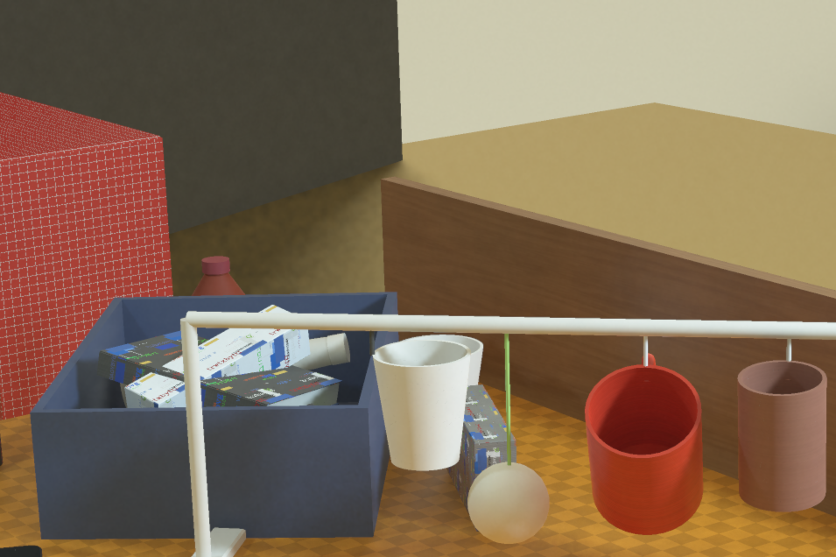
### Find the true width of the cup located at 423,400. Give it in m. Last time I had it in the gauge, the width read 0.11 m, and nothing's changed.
0.11 m

